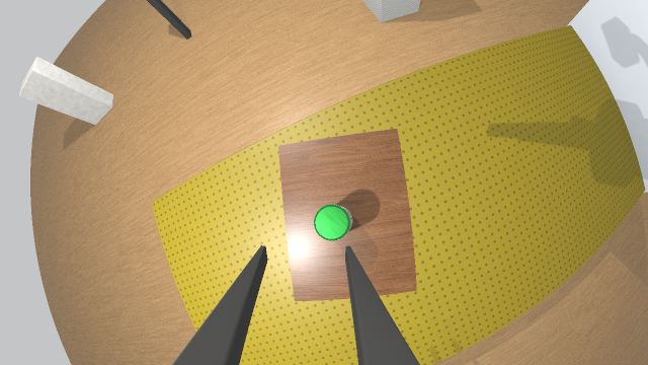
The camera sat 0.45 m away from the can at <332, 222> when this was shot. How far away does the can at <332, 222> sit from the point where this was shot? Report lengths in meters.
0.45
